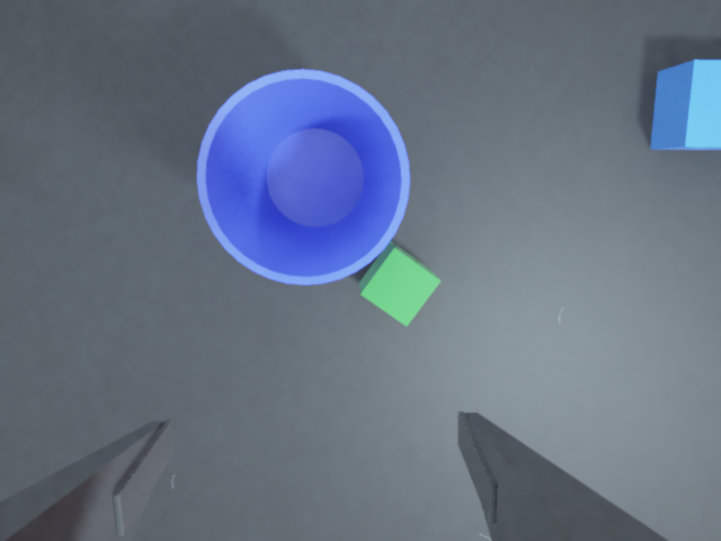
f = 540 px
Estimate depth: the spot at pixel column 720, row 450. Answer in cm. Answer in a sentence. The range from the camera to the spot at pixel column 720, row 450 is 30.7cm.
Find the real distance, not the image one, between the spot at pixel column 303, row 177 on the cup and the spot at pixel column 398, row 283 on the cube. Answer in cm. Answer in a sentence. A string stretched from the spot at pixel column 303, row 177 on the cup to the spot at pixel column 398, row 283 on the cube would measure 7.1cm.
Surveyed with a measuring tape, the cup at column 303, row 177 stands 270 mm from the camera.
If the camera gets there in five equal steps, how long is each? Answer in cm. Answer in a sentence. It works out to 5.4cm.
